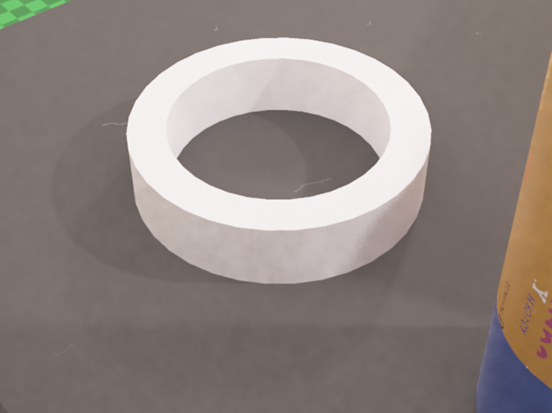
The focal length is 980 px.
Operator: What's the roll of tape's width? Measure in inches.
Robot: The roll of tape: about 4 inches.
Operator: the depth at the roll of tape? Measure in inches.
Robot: 12 inches, roughly.
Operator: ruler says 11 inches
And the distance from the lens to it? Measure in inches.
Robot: That's given as 11 inches.
